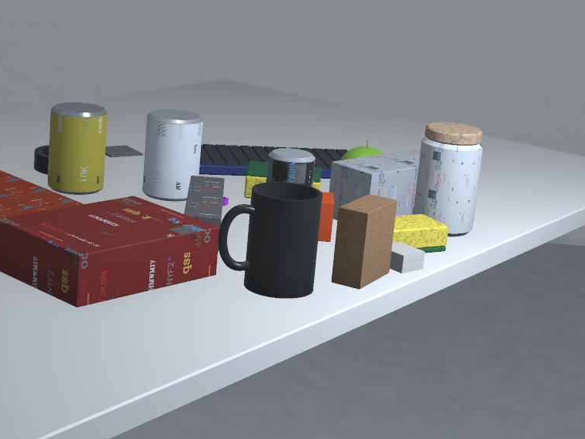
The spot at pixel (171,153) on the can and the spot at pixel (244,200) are 0.13 m apart.
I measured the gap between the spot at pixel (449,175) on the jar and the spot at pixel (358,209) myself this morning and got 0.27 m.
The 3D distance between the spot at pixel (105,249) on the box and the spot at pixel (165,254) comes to 0.09 m.
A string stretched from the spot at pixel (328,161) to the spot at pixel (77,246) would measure 0.72 m.
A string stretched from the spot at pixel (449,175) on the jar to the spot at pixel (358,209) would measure 0.27 m.
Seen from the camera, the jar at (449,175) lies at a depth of 1.79 m.
